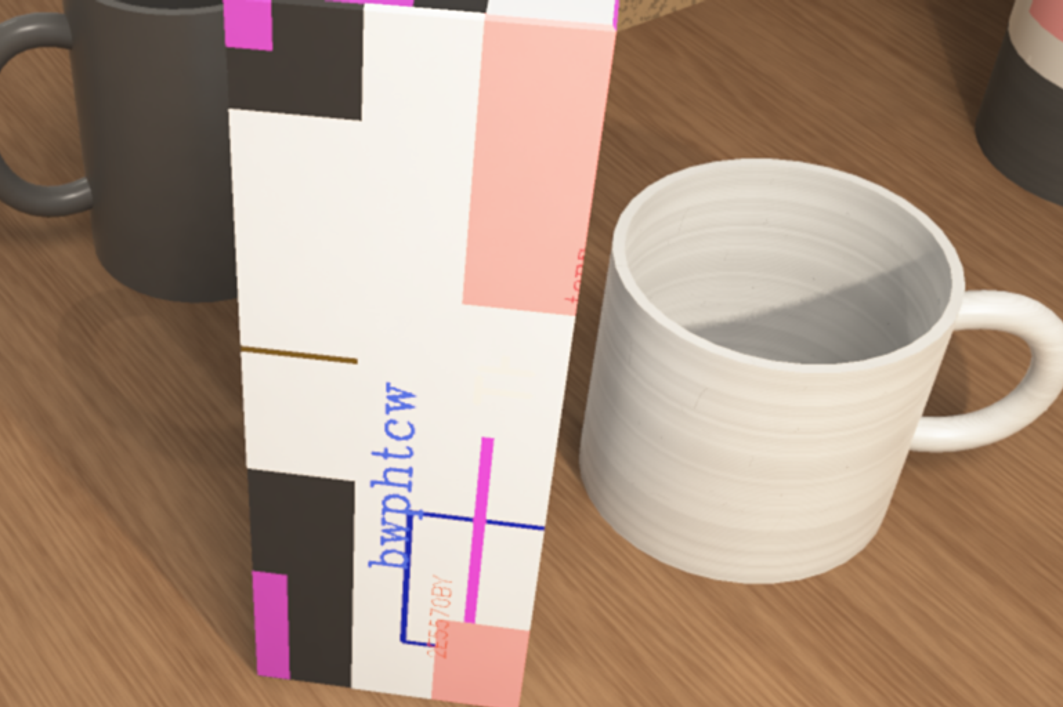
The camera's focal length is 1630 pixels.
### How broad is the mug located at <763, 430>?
12.4 cm

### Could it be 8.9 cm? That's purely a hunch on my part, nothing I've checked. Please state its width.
12.4 cm

